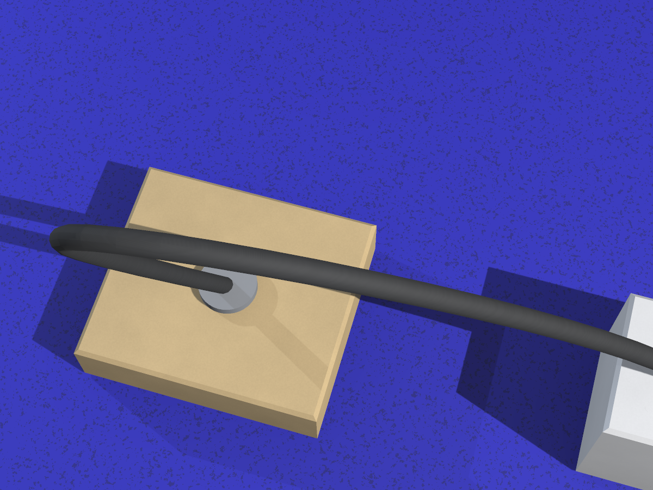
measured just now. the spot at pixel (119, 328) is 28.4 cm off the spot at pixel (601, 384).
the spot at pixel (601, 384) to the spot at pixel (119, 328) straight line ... 28.4 cm
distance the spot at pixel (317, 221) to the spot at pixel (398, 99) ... 13 cm
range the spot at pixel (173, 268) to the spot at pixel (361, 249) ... 13.6 cm
